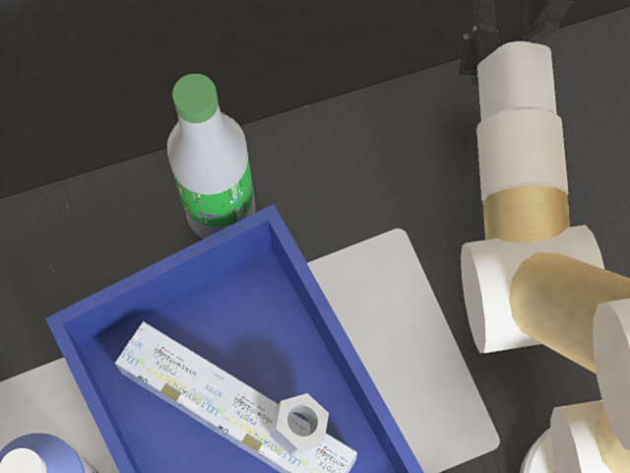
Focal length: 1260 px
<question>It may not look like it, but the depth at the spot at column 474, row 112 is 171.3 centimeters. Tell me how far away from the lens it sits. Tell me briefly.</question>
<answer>The camera is separated from the spot at column 474, row 112 by 171.3 centimeters.</answer>
